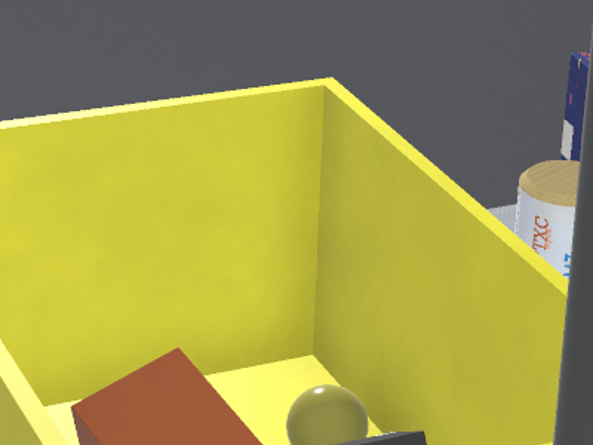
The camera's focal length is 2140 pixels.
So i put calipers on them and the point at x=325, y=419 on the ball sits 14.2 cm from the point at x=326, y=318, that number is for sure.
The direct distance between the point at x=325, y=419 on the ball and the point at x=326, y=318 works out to 14.2 cm.
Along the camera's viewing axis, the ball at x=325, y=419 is 137.6 cm out.
